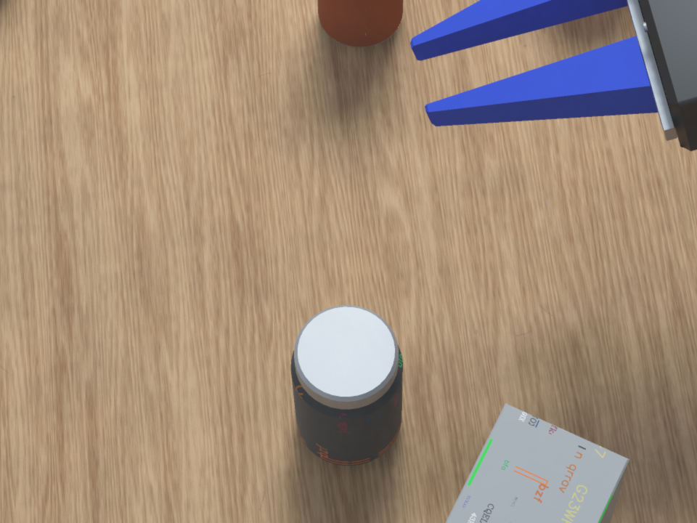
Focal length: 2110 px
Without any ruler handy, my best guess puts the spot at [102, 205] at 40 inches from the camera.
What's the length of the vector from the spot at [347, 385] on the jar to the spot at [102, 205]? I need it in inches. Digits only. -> 9.4
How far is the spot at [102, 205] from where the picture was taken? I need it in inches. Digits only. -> 50.1
